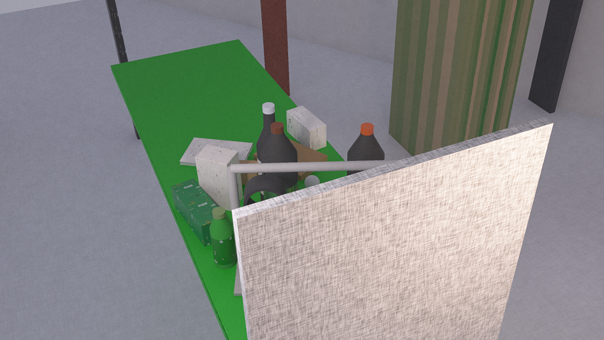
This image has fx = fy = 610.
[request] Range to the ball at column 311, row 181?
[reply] ~66.4 in
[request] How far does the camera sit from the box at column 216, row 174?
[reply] ~62.6 in
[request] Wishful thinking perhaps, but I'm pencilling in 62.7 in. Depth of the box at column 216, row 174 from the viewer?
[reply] ~62.6 in
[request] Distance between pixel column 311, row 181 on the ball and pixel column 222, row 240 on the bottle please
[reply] ~14.3 in
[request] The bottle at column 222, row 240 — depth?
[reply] ~55.9 in
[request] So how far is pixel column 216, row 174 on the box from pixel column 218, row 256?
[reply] ~9.4 in
